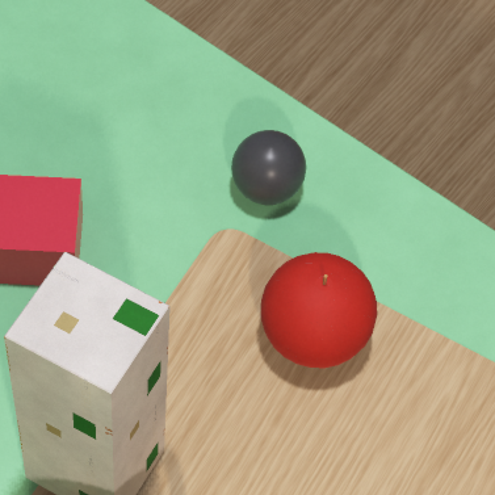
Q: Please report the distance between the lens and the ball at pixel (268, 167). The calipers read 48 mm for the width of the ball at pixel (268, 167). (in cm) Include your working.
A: Actual size = 4.8 cm (from the question)
Edge pixels: (231, 167), (305, 167)
Size in the image = 305 - 231 = 74 px
Focal length ~ 1590 px
Distance = focal length * actual size / size in the image = 1590 * 4.8 / 74 = 103.1 cm
